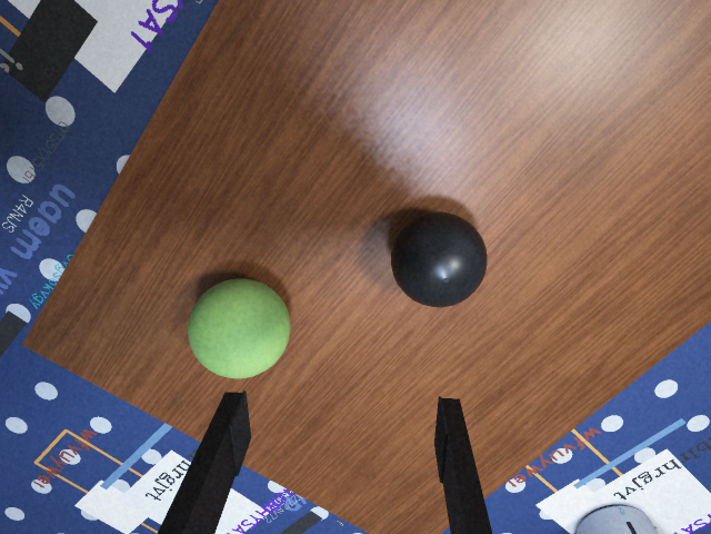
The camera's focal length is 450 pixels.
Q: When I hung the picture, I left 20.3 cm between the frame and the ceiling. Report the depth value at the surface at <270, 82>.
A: about 26 cm
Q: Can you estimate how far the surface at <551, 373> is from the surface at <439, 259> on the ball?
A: about 16.1 cm
